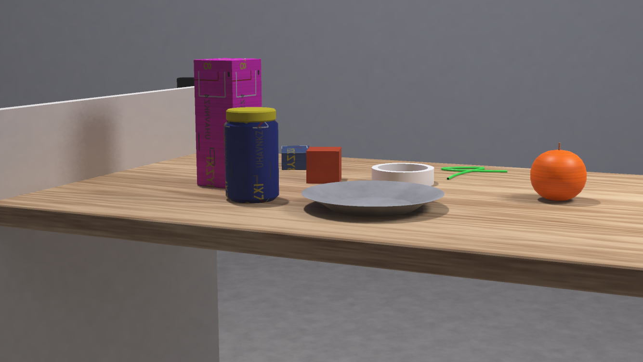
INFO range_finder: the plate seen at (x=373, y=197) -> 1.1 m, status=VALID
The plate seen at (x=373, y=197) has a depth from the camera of 1.1 m.
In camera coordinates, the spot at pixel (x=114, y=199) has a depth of 1.11 m.
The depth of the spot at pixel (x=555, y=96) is 3.85 m.
